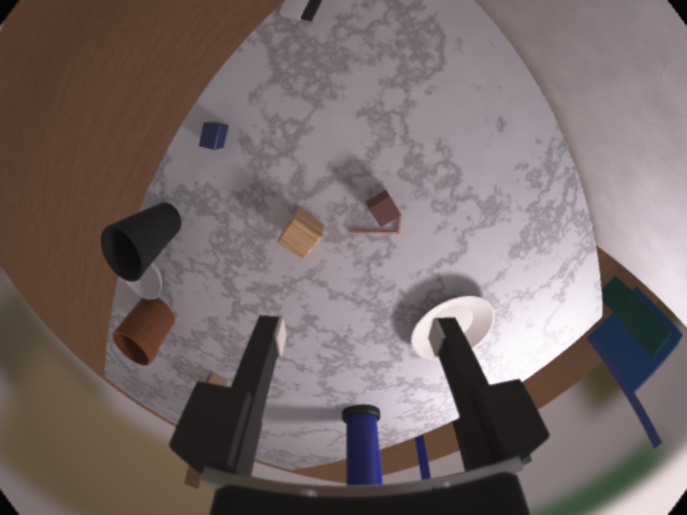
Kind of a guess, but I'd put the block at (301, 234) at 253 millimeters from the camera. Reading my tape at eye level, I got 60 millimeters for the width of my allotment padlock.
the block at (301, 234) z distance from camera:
268 millimeters
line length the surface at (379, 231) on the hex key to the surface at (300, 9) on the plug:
270 millimeters
